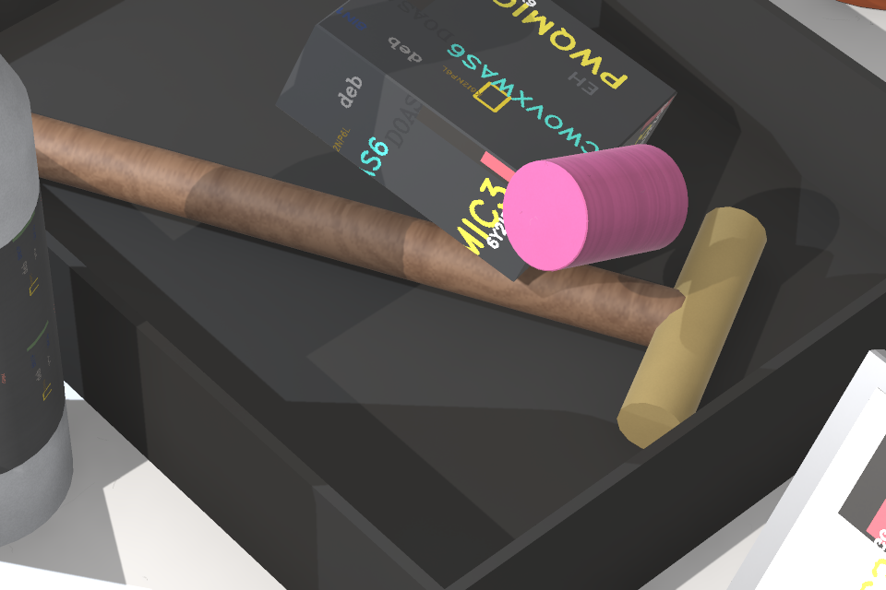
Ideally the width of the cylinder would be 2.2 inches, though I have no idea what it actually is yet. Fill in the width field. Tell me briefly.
Approximately 1.6 inches.

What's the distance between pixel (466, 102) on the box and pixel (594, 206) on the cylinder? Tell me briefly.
About 3.6 inches.

